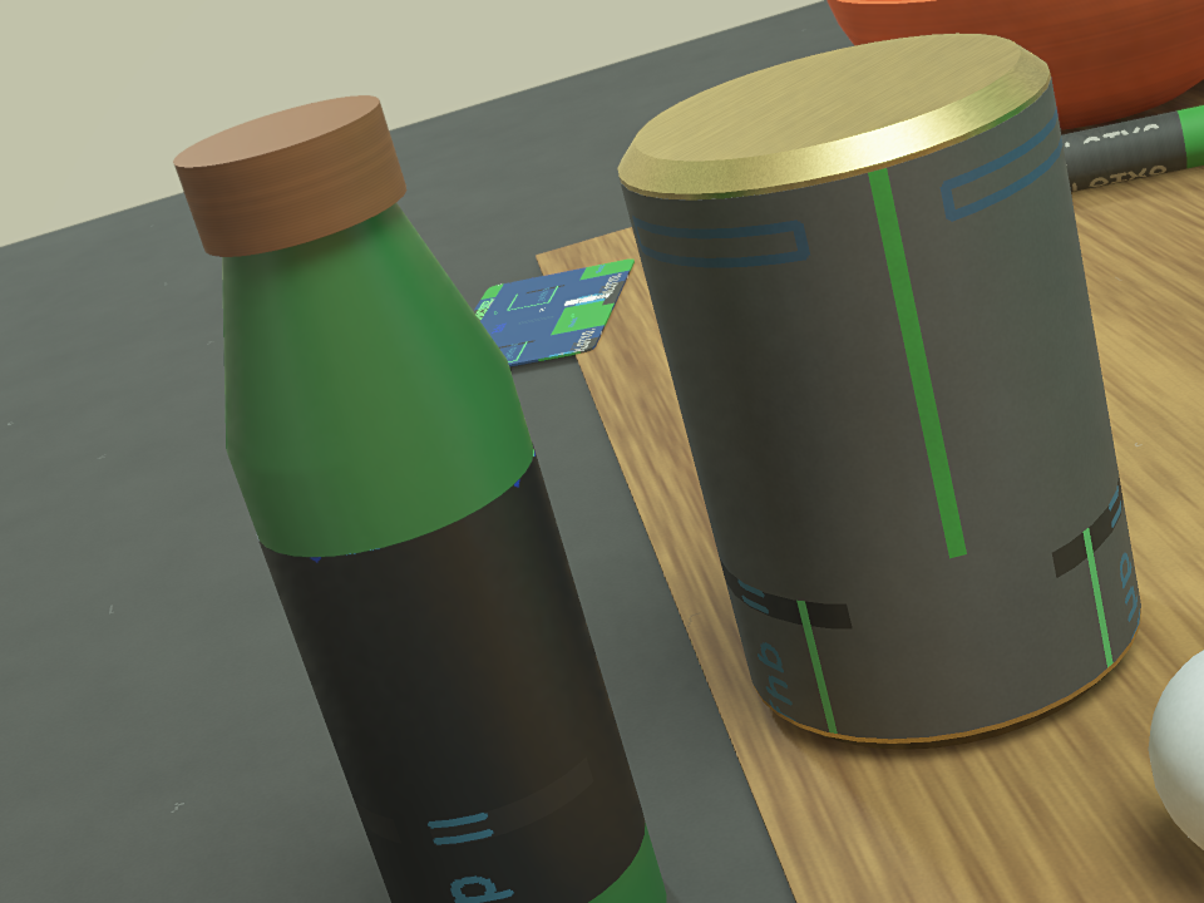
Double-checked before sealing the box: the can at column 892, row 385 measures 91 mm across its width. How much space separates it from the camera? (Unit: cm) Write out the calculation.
Real size: about 9.1 cm (as stated)
Edge pixels: (691, 449), (1096, 348)
Size in the image = sqrt((1096 - 691)^2 + (449 - 348)^2) = 417 px
Focal length: about 1870 px
Depth = focal length * real size / size in the image = 1870 * 9.1 / 417 = 40.8 cm
